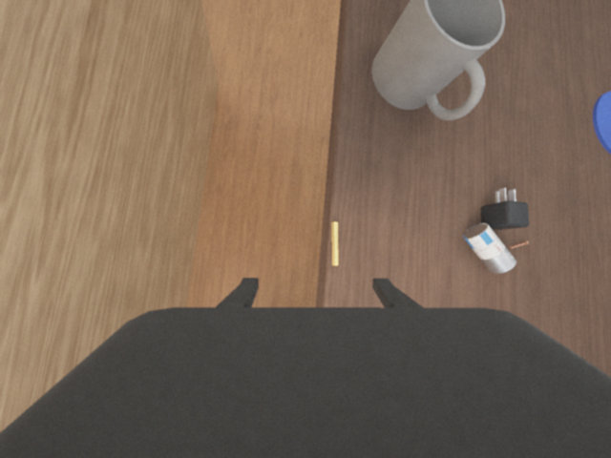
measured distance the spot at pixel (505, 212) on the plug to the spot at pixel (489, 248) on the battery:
41mm
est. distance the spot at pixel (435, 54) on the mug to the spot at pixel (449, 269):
207mm
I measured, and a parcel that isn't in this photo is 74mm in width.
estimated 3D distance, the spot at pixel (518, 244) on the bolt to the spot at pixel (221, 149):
1125mm
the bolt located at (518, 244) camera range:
287mm
